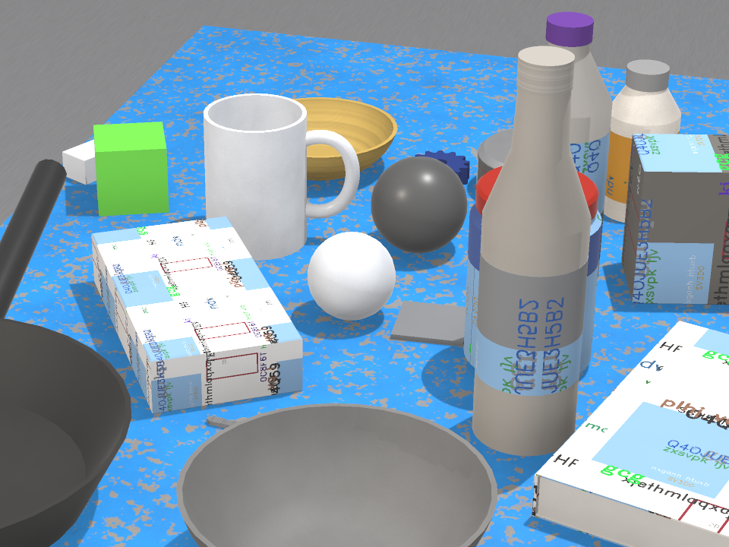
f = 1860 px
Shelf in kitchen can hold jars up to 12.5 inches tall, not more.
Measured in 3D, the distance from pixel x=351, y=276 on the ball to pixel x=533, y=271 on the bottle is 7.4 inches.
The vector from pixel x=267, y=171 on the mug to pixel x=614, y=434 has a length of 13.2 inches.
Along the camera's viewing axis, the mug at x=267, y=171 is 49 inches out.
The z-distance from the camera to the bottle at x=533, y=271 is 39.6 inches.
